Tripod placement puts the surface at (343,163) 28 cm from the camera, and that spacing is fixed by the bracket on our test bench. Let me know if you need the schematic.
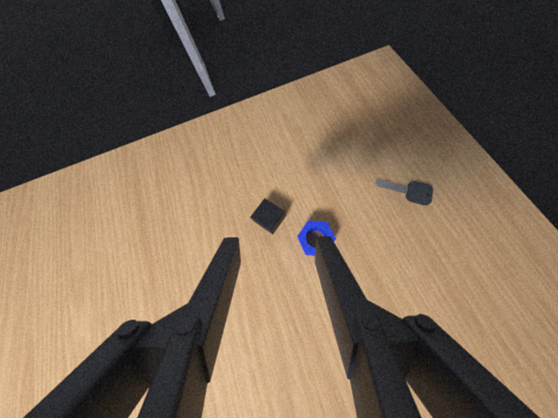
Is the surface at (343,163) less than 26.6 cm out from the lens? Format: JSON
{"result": false}
